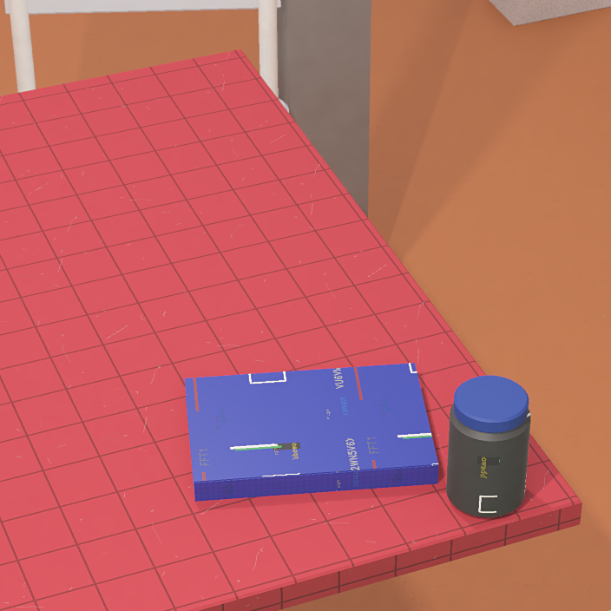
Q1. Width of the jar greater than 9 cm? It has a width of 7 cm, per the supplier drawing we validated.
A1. No.

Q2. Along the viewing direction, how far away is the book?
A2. 194 cm.

